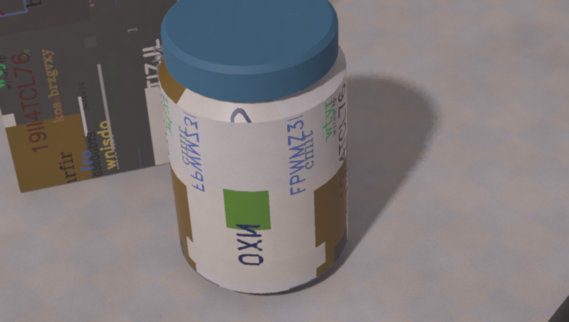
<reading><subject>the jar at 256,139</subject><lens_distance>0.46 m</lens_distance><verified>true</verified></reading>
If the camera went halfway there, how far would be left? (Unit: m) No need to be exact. 0.23
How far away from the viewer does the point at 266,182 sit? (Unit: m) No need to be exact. 0.47
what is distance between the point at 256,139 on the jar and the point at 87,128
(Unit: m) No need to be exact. 0.14
